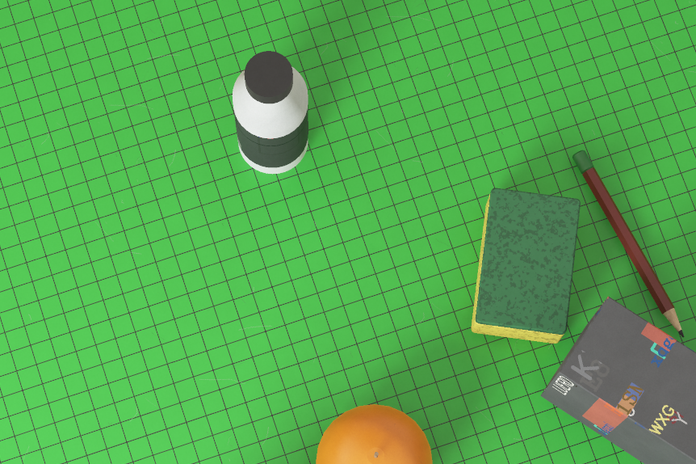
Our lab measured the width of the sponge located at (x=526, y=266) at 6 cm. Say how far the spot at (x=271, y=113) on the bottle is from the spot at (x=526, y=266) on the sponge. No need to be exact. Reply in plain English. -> I get 19 cm.
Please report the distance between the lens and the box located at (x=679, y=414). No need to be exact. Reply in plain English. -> The depth is 108 cm.
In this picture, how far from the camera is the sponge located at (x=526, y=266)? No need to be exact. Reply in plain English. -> That's 115 cm.
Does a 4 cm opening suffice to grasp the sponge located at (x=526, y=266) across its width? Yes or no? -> No.
